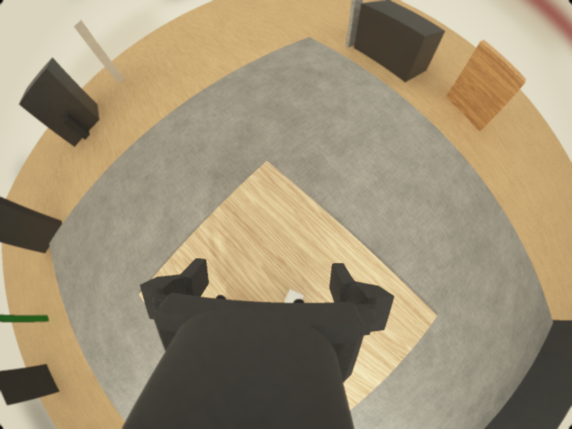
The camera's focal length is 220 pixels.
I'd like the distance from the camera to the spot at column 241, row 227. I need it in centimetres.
~40.6cm
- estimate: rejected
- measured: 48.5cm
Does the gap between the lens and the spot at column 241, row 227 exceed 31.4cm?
yes
